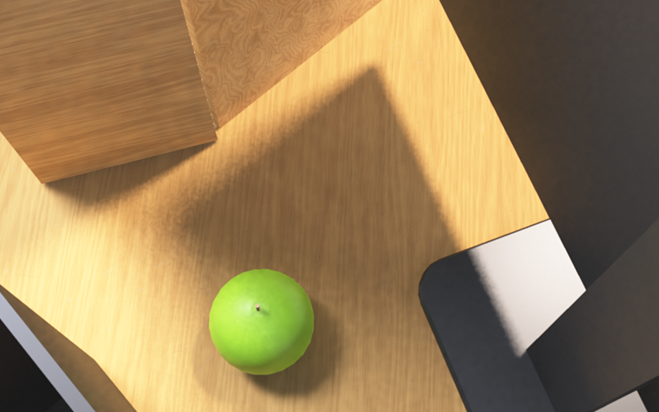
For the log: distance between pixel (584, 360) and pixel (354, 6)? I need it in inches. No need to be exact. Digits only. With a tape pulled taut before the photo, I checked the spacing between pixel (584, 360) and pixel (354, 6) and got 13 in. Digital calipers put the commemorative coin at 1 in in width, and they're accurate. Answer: 13
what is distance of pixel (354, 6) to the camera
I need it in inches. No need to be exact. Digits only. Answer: 27
